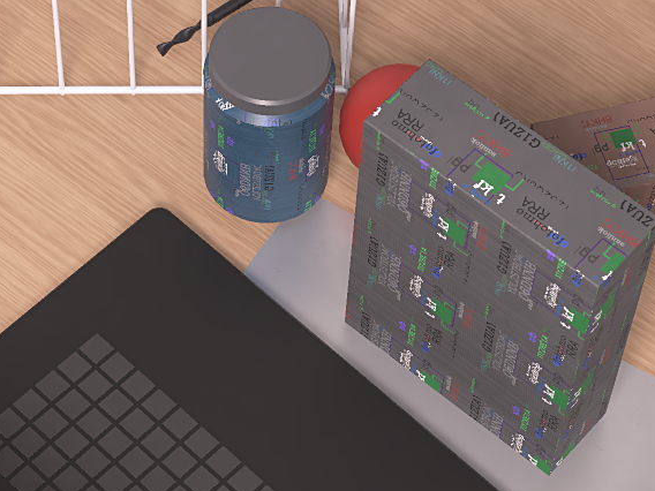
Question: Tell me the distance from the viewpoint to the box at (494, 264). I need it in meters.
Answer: 1.39 m

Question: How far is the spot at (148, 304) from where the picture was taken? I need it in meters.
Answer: 1.56 m

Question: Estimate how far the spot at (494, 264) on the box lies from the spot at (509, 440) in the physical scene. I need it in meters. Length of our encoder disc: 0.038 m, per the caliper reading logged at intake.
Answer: 0.18 m

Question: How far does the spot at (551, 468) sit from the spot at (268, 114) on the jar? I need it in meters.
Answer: 0.28 m

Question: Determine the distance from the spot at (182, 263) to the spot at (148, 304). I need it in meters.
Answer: 0.04 m

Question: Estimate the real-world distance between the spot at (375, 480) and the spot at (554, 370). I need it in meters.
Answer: 0.15 m

